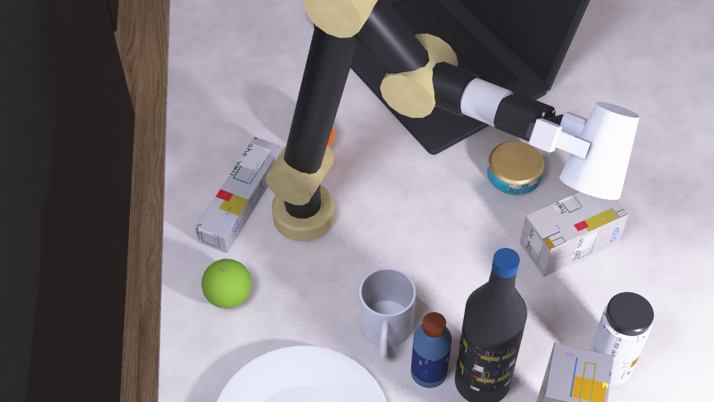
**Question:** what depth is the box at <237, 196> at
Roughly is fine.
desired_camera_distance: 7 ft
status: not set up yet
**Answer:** around 5 ft

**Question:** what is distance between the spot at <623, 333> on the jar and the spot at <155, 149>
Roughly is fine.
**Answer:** around 5 ft

